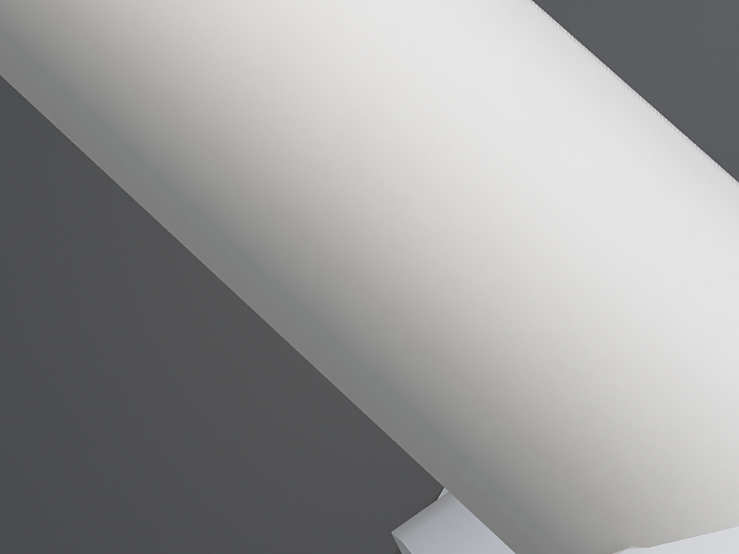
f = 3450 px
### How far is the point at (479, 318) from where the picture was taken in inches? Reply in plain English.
About 25 inches from the camera.

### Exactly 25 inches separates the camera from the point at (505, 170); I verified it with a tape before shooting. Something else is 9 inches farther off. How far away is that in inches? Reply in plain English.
That comes to 34 inches.

